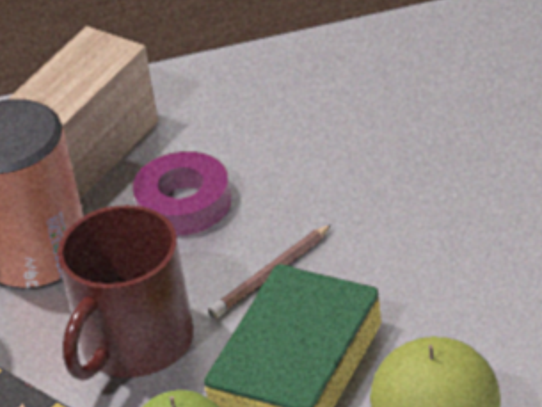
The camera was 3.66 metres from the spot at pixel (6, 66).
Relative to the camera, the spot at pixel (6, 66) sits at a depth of 3.66 metres.
